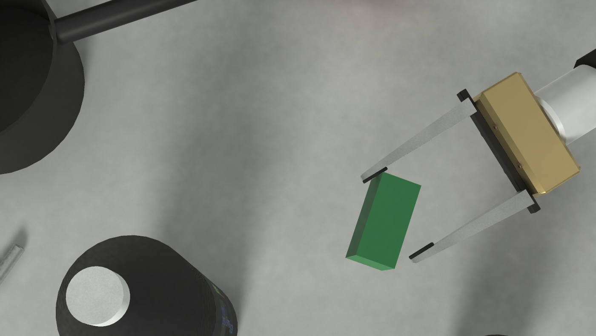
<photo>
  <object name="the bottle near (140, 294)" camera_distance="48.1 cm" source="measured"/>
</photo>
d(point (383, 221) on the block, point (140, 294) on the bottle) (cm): 20.9
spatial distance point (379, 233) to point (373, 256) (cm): 1.7
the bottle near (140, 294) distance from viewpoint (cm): 48.1
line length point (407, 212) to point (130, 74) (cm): 31.9
